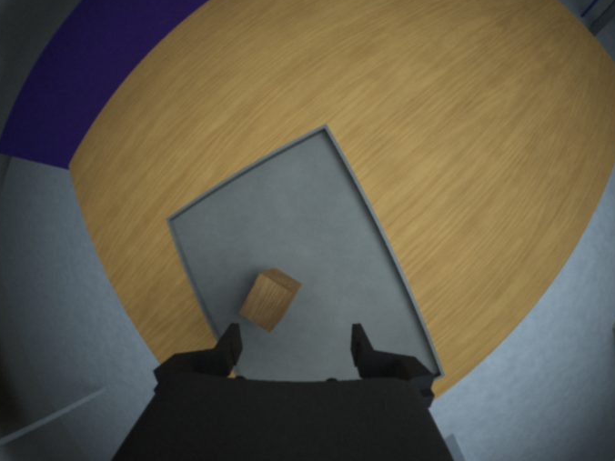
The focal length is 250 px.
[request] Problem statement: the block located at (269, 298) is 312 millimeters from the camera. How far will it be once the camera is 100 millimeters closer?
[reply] 212 millimeters
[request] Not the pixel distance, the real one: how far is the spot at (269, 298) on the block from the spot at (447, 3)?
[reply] 698 millimeters
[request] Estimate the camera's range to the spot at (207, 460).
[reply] 56 millimeters
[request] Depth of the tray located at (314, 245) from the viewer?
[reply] 370 millimeters
